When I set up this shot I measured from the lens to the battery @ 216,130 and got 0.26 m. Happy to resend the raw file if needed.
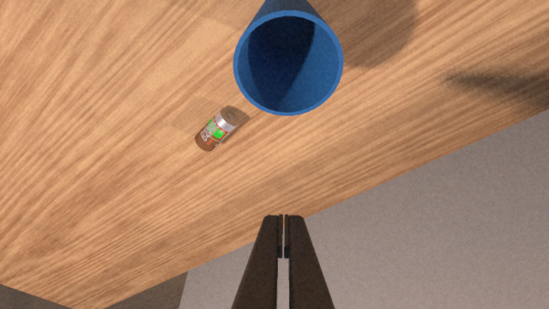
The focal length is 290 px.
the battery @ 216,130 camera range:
0.26 m
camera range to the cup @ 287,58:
0.21 m
